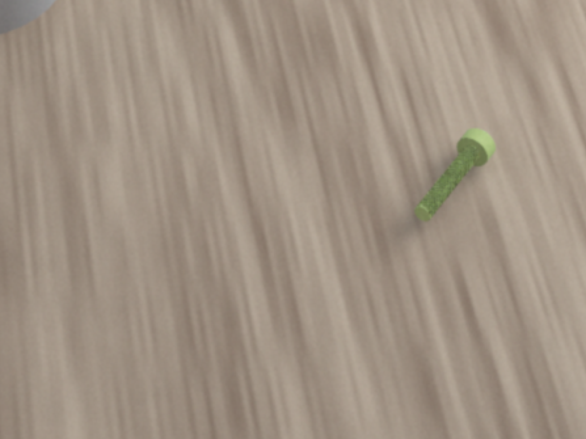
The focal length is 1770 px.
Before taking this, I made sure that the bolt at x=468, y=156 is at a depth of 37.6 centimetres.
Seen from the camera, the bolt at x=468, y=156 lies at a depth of 37.6 centimetres.
